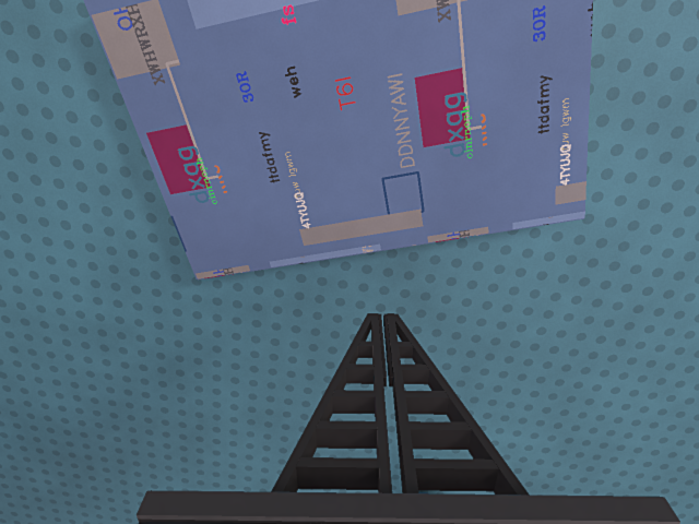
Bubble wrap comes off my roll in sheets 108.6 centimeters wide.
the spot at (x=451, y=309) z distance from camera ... 28.7 centimeters
